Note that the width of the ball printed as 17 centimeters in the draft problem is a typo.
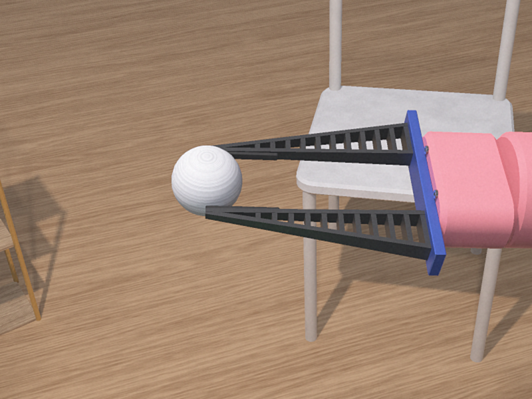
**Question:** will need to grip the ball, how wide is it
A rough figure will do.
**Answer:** 4 centimeters.

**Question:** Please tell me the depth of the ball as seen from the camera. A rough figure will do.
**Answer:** 42 centimeters.

